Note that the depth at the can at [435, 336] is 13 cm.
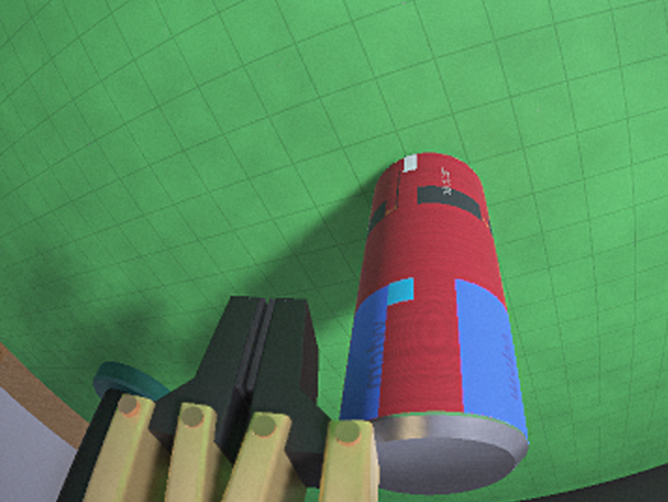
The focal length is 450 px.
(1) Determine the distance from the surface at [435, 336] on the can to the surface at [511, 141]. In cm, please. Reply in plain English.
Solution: The vector from the surface at [435, 336] on the can to the surface at [511, 141] has a length of 12.8 cm.
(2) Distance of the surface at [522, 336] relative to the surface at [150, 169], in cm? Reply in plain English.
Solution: The Euclidean distance from the surface at [150, 169] to the surface at [522, 336] measures 28 cm.
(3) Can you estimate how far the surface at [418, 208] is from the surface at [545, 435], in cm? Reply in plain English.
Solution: Measured in 3D, the distance from the surface at [545, 435] to the surface at [418, 208] is 36.4 cm.
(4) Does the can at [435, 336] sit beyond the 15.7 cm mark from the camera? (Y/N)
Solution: N
